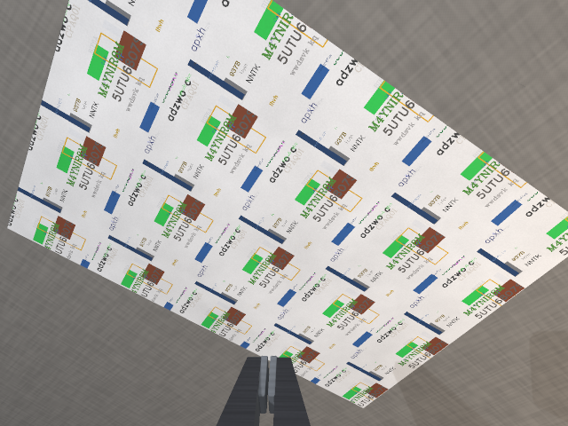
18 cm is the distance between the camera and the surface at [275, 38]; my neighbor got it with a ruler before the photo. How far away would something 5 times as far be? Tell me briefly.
That comes to 90 cm.
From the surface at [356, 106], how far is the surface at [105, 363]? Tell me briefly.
It comes to 28.4 cm.
